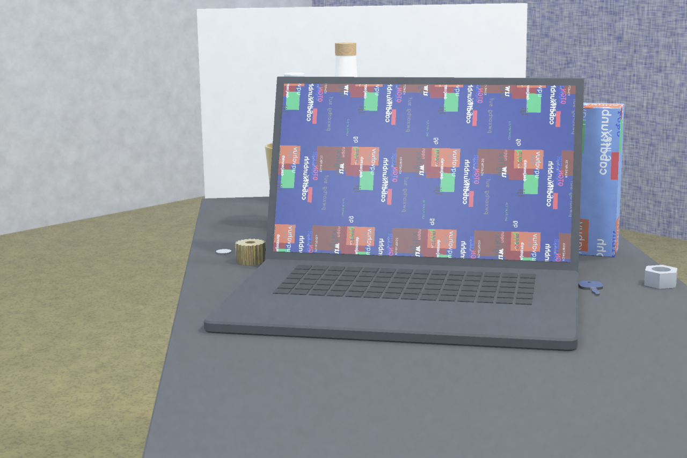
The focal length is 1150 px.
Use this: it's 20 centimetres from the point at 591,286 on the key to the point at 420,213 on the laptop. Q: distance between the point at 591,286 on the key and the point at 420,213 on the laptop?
20 centimetres
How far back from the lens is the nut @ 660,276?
118 centimetres
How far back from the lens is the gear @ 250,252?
129.3 centimetres
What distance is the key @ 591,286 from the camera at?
118.5 centimetres
